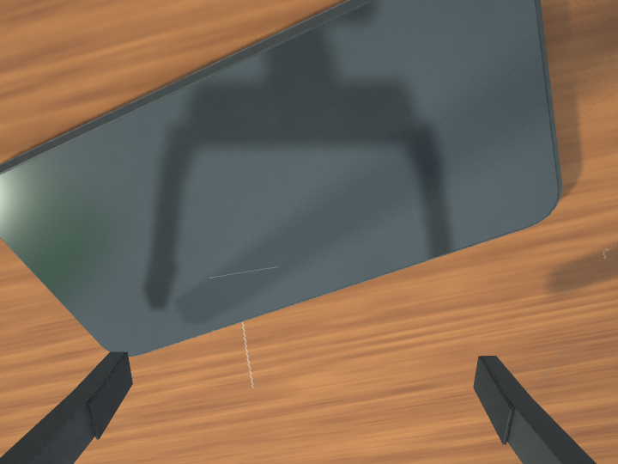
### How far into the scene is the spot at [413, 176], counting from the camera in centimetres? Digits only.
11.1

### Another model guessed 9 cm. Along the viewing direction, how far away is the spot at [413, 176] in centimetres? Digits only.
11.1

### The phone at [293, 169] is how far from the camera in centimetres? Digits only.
11

